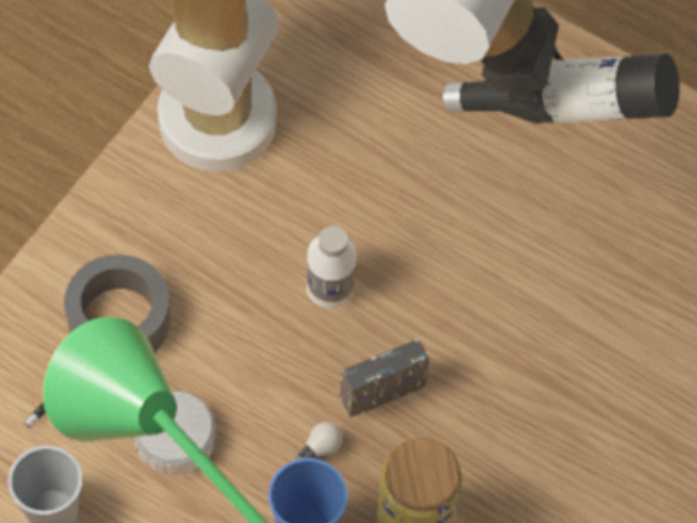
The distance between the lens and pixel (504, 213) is 2.48 m.
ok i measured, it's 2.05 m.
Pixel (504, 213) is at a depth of 2.05 m.
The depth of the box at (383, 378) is 1.91 m.
